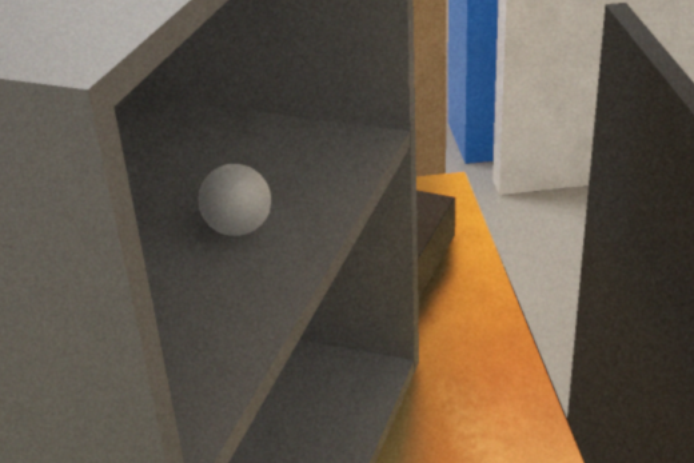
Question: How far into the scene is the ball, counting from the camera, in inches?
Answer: 23.2

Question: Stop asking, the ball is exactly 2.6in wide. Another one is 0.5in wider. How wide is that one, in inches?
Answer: 3.1

